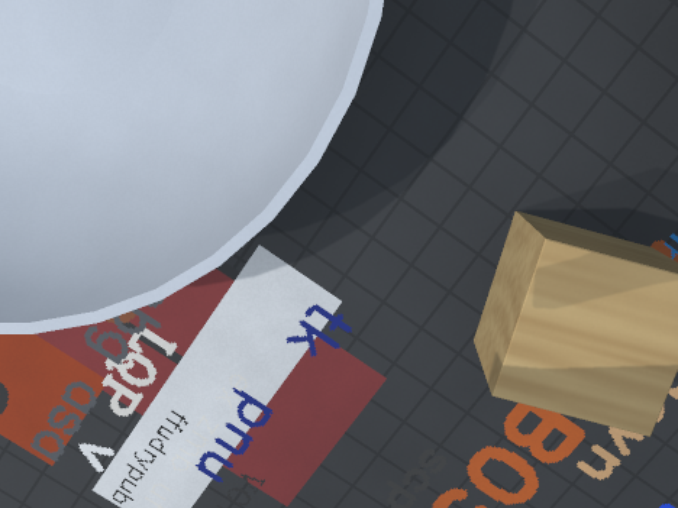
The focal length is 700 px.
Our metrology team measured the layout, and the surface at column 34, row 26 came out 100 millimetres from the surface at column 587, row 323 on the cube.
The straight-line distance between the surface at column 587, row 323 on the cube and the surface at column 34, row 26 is 100 millimetres.
